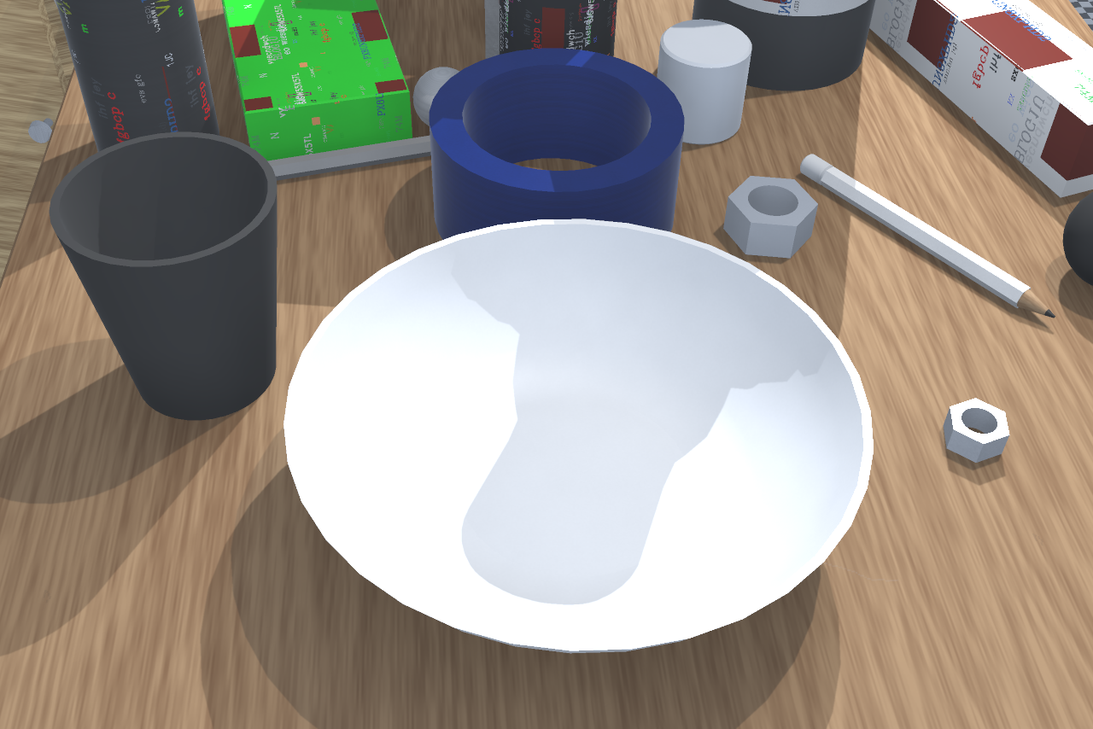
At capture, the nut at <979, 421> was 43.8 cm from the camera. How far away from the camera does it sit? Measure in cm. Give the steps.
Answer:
Depth = 43.8 cm (given)
No estimate is needed, so the answer is 43.8 cm.
